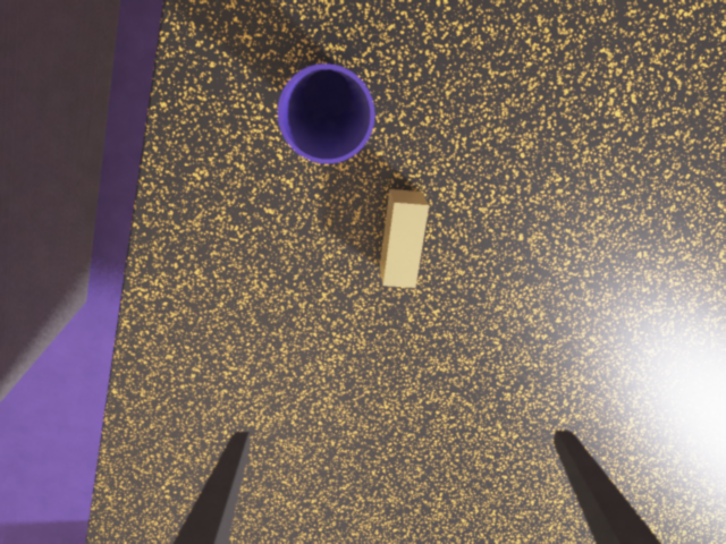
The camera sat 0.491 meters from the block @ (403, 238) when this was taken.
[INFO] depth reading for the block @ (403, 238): 0.491 meters
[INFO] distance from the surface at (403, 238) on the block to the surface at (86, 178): 0.85 meters
